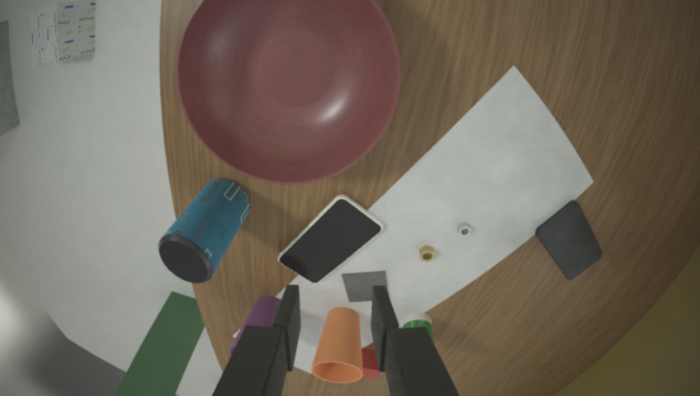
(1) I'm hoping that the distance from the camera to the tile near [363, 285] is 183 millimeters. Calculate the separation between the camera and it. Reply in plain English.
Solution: Seen from the camera, the tile near [363, 285] lies at a depth of 429 millimeters.
